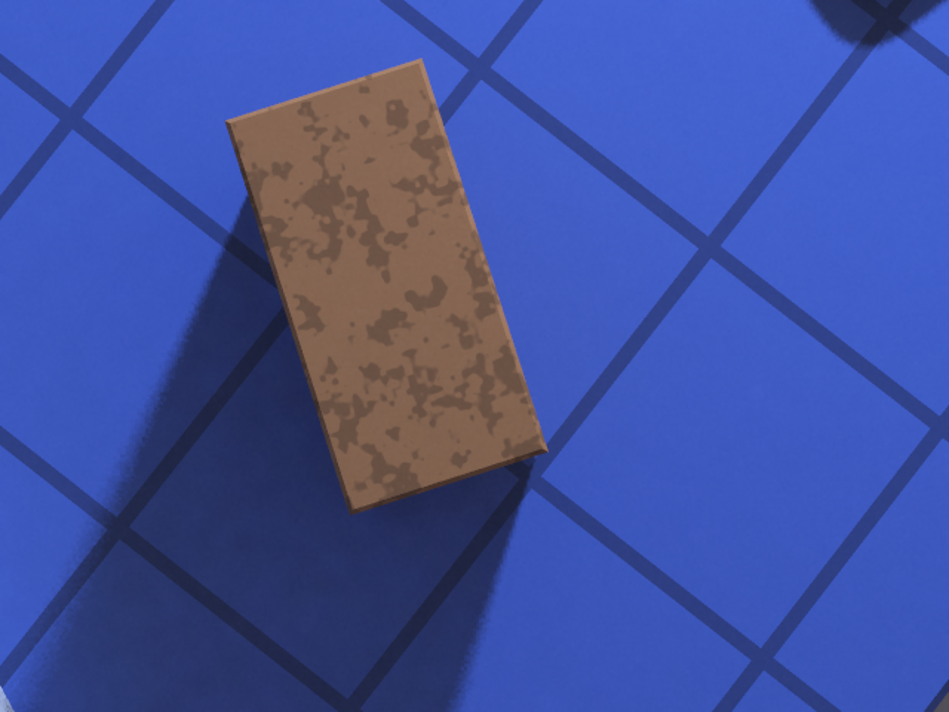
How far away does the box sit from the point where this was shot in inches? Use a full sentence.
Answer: In camera coordinates, the box has a depth of 13.3 in.
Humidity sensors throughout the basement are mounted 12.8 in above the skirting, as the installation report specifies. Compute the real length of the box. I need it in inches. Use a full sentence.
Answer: The span of the box along its longest direction is 2.7 in.
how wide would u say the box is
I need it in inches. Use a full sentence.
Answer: In reality, the box is 1.3 in wide.
